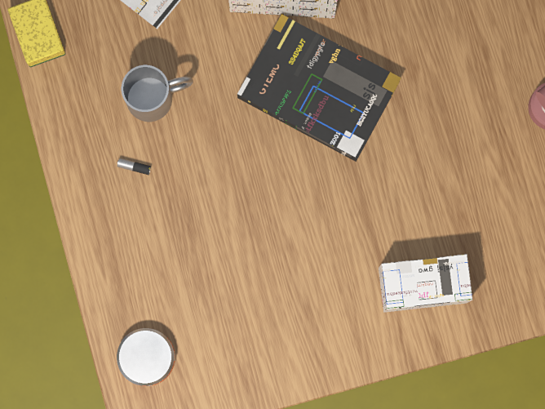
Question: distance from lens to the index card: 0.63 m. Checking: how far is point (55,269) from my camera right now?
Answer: 3.3 m.

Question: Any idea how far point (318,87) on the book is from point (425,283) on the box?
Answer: 0.34 m.

